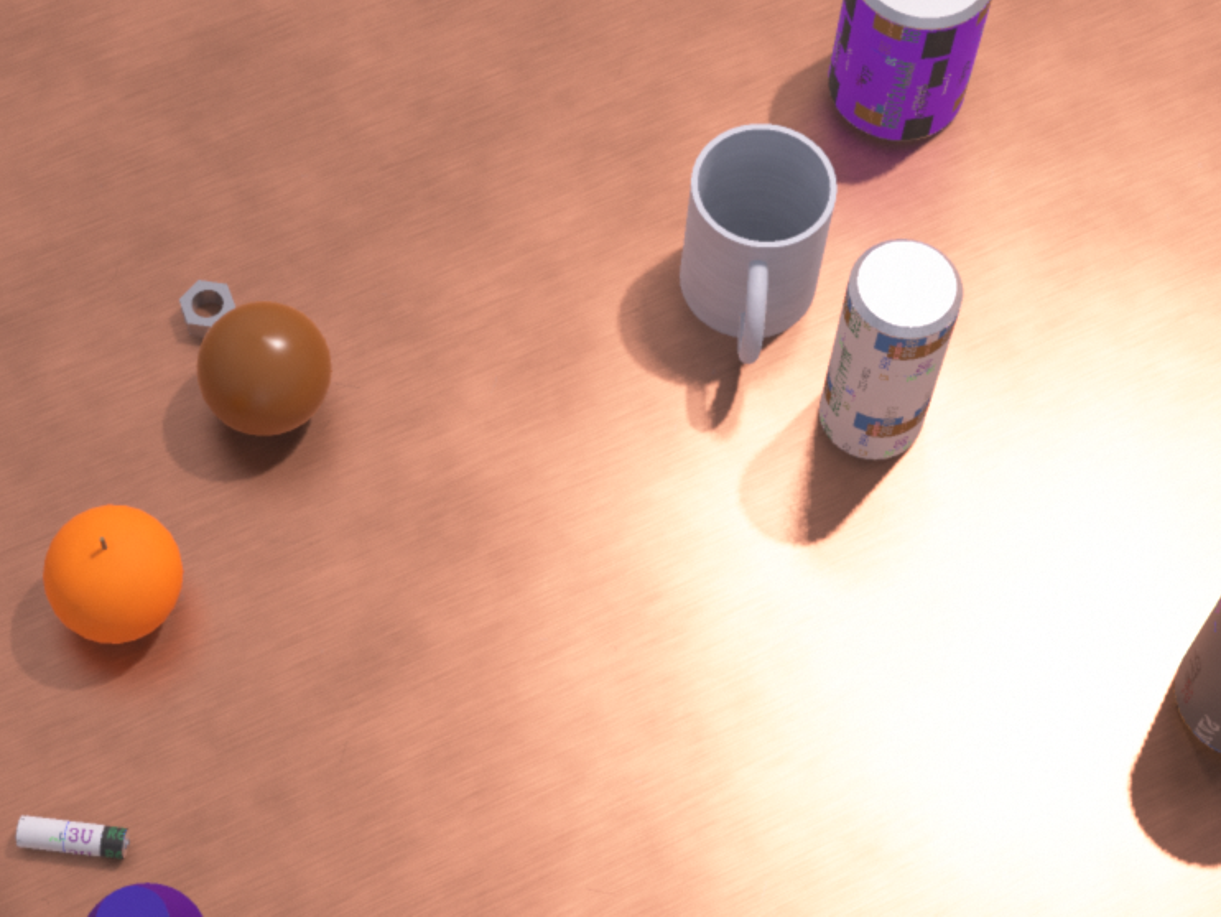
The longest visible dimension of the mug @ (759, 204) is 0.11 m.
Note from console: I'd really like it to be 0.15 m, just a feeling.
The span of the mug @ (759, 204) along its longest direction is 0.11 m.
